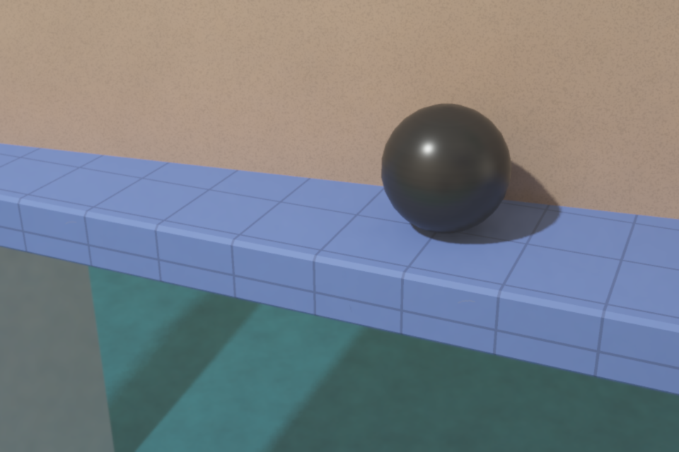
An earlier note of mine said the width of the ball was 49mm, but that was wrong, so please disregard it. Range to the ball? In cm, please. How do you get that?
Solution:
Real size ~ 5.5 cm
Edge pixels: (381, 168), (511, 168)
Size in the image = 511 - 381 = 130 px
Focal length ~ 900 px
Distance from the camera = focal length * real size / size in the image = 900 * 5.5 / 130 = 38.1 cm
